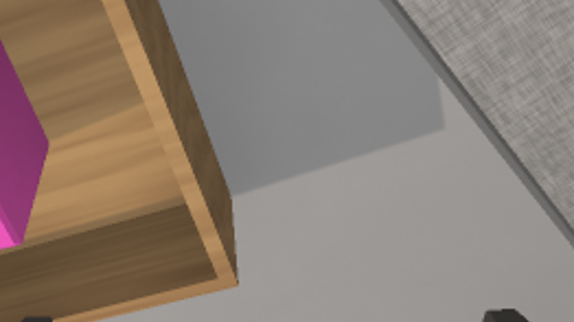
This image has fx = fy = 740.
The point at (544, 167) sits 1.31 m from the camera.
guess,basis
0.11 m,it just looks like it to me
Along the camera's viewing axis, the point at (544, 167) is 1.31 m out.
